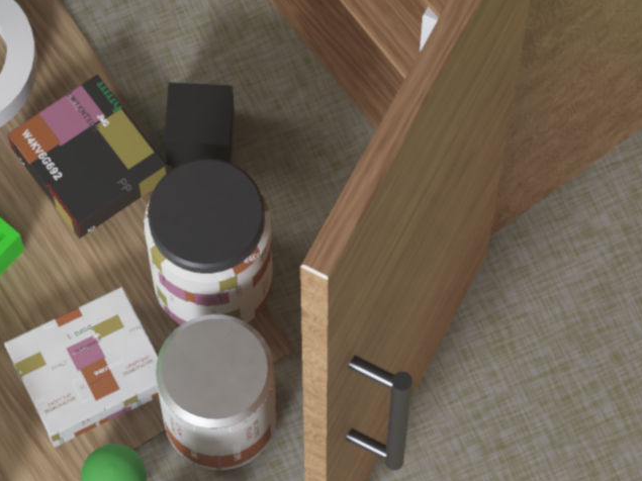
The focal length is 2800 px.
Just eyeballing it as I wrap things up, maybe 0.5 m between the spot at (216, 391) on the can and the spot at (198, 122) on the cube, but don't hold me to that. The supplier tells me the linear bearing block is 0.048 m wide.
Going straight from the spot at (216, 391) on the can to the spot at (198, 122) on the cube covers 0.2 m.
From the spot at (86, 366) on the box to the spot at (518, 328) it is 0.3 m.
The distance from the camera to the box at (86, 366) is 1.8 m.
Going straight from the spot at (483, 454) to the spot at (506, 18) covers 0.5 m.
